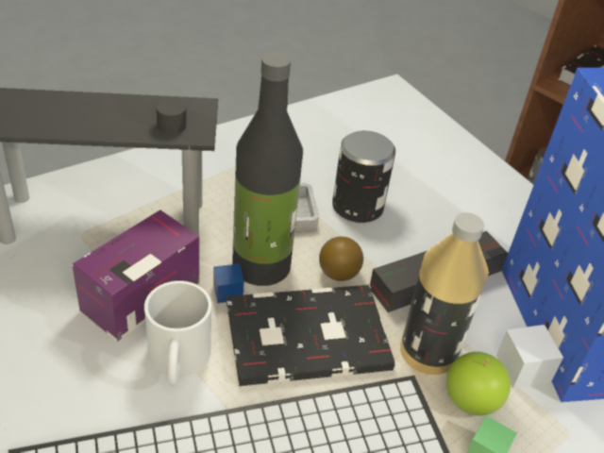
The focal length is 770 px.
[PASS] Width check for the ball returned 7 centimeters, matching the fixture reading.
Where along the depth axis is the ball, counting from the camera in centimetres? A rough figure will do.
120 centimeters.
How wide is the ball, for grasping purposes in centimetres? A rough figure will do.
According to the information above, 7 centimeters.
